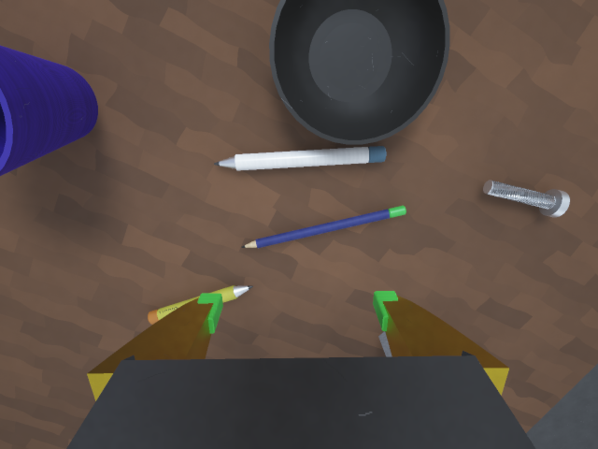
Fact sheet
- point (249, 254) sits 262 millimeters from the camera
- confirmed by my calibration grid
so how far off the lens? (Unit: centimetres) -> 26.2 cm
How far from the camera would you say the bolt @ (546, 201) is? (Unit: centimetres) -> roughly 24 cm
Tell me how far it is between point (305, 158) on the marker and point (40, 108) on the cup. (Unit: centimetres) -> roughly 14.1 cm
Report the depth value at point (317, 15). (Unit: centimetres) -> roughly 20 cm
